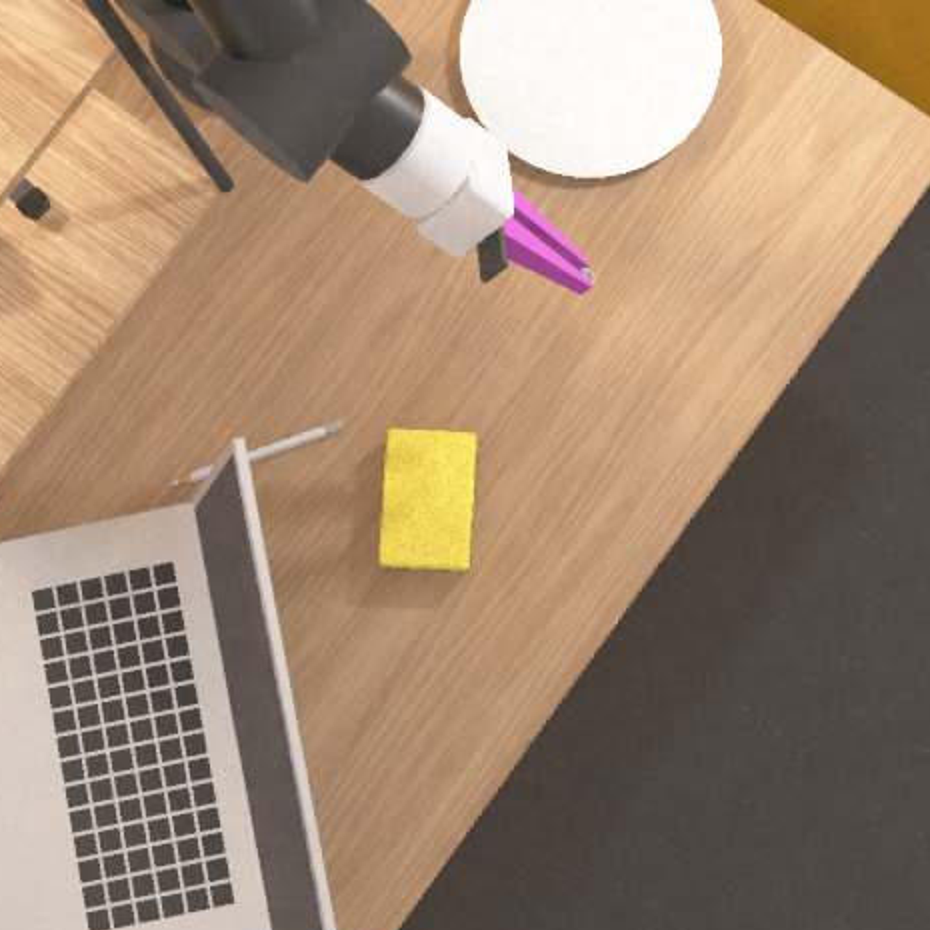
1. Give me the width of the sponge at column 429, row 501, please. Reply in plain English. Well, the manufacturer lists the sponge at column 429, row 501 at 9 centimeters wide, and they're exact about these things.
Width-wise, the sponge at column 429, row 501 comes in at 9 centimeters.
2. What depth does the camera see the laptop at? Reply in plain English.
Relative to the camera, the laptop sits at a depth of 178 centimeters.
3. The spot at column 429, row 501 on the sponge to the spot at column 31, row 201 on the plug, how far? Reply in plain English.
Going straight from the spot at column 429, row 501 on the sponge to the spot at column 31, row 201 on the plug covers 51 centimeters.
